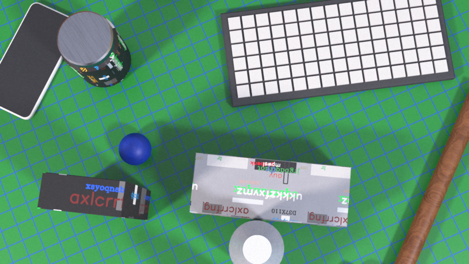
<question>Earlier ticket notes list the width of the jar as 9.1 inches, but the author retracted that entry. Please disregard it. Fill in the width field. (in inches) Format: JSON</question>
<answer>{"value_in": 2.8}</answer>
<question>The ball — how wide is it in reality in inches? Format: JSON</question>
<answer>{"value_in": 1.6}</answer>
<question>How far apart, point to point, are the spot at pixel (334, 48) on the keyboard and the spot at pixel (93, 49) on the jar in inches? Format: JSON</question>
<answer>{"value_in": 12.5}</answer>
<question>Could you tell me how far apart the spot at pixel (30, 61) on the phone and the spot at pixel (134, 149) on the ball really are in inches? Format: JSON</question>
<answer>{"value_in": 7.8}</answer>
